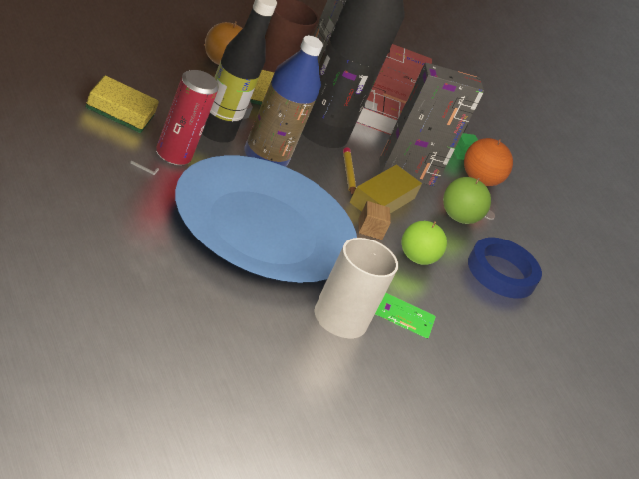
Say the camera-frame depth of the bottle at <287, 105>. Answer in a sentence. The distance between the lens and the bottle at <287, 105> is 212 centimeters.
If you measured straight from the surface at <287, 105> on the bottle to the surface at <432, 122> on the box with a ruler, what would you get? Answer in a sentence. The segment joining the surface at <287, 105> on the bottle and the surface at <432, 122> on the box has a length of 24 centimeters.
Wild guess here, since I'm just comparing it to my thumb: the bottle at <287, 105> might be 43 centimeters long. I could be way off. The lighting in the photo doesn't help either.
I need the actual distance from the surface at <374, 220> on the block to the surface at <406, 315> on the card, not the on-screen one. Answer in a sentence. The surface at <374, 220> on the block and the surface at <406, 315> on the card are 17 centimeters apart.
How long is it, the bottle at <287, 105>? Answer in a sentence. The span of the bottle at <287, 105> along its longest direction is 20 centimeters.
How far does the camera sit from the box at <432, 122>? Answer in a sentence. Relative to the camera, the box at <432, 122> sits at a depth of 223 centimeters.
